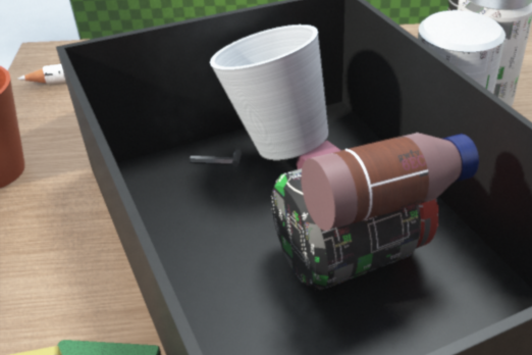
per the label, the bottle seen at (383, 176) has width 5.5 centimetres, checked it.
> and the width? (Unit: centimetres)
5.5 centimetres
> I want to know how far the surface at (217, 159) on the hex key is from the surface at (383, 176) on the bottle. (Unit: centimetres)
30.4 centimetres
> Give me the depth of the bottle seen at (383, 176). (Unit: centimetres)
48.4 centimetres
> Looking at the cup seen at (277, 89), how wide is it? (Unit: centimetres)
9.3 centimetres
